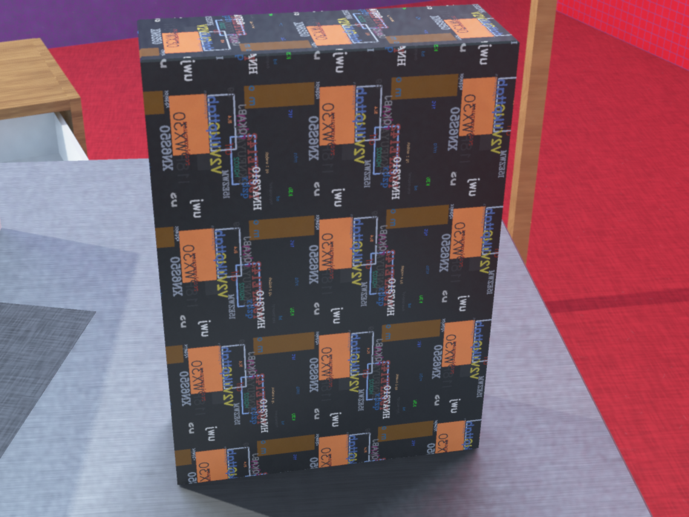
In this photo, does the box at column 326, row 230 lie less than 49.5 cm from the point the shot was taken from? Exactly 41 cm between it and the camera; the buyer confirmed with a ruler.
yes
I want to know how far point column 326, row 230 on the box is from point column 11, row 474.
about 18.8 cm
